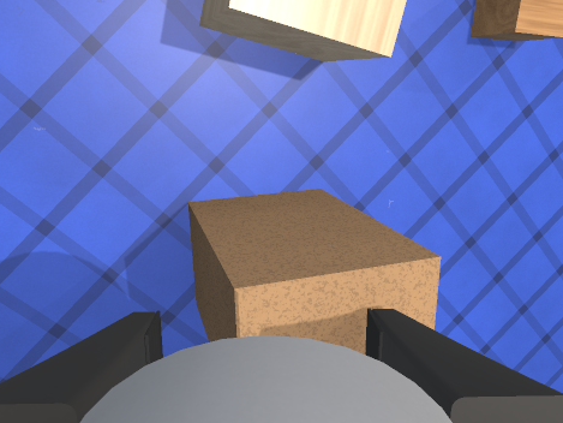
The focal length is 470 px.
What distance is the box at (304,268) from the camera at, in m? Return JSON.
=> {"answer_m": 0.137}
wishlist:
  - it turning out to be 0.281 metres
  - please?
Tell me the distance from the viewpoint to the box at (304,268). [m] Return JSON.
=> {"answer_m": 0.137}
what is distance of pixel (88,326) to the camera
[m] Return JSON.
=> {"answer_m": 0.213}
